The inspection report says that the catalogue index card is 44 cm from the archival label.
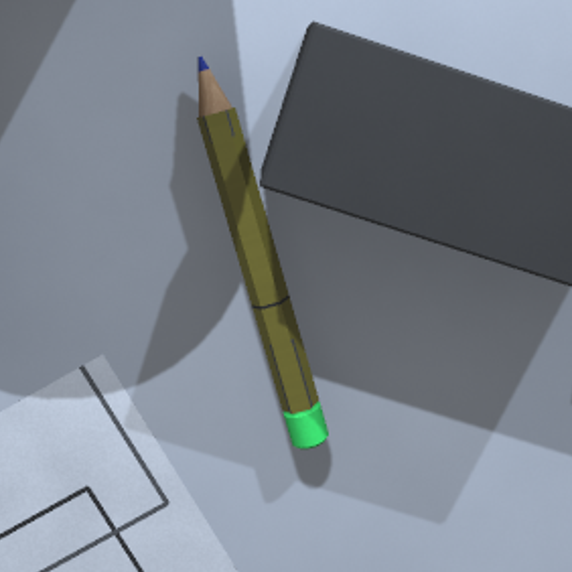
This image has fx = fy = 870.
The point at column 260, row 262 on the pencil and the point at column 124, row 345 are 4.4 cm apart.
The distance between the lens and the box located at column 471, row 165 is 18.7 cm.
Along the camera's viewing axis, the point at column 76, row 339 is 23 cm out.
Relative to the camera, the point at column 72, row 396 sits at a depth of 23.4 cm.
